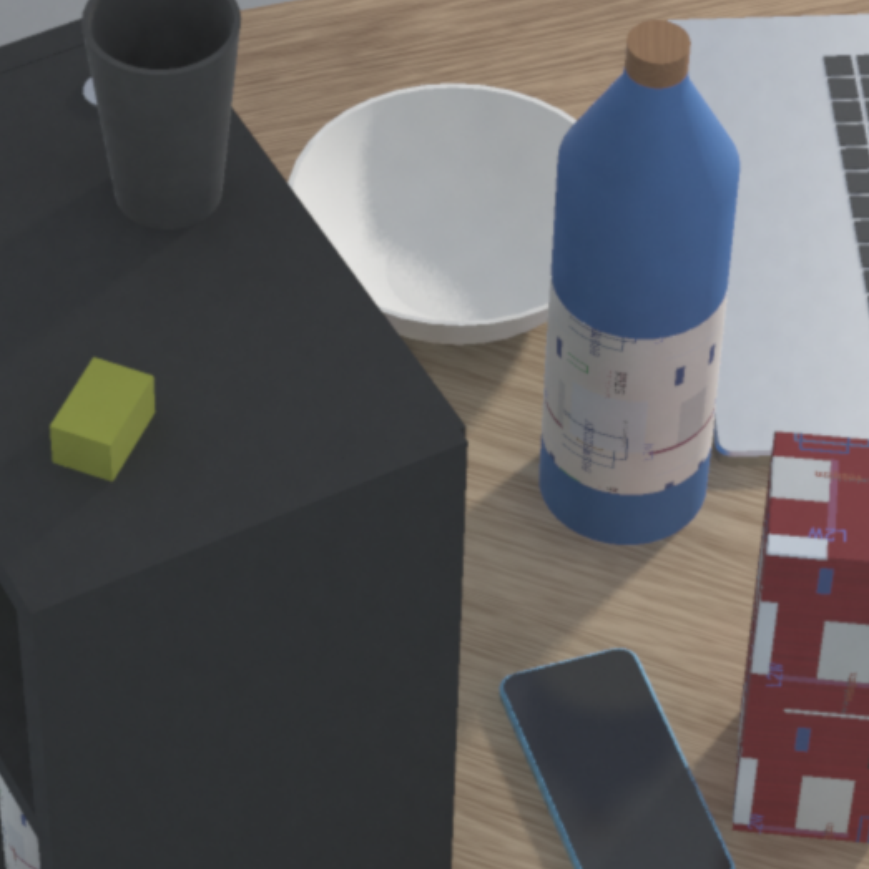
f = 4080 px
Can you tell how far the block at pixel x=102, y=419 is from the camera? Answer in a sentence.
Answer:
I'd say 1.68 meters.
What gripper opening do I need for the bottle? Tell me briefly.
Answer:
About 0.09 meters across.
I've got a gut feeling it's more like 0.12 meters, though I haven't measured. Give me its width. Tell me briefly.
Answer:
0.09 meters or so.
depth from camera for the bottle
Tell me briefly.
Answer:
Estimated at 1.97 meters.
